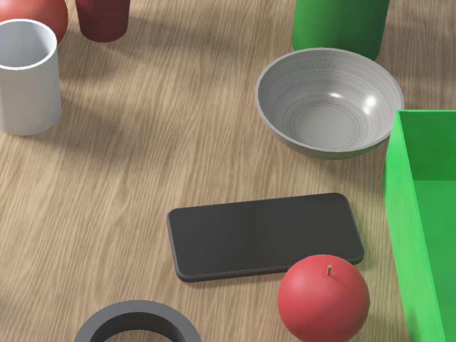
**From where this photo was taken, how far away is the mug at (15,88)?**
The mug at (15,88) is at a depth of 1.041 m.

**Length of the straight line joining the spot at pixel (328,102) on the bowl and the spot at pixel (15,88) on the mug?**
The Euclidean distance from the spot at pixel (328,102) on the bowl to the spot at pixel (15,88) on the mug measures 0.292 m.

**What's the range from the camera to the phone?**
The distance between the lens and the phone is 1.001 m.

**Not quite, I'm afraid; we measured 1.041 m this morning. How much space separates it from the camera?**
The z-distance from the camera to the phone is 1.041 m.

